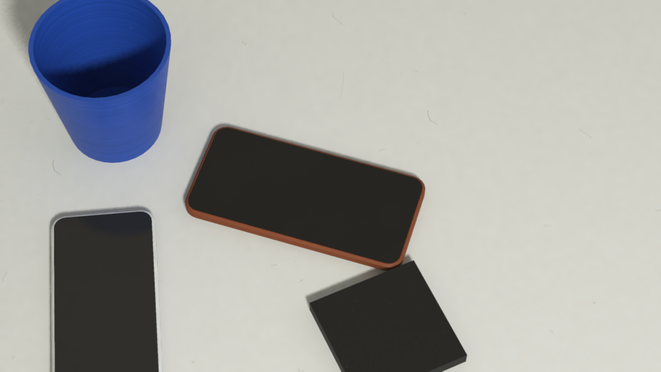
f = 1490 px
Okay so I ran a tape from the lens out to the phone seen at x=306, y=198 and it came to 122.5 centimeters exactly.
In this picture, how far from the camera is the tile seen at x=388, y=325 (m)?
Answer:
1.163
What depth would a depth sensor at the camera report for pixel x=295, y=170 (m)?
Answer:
1.239
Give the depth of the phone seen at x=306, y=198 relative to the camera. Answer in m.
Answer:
1.225
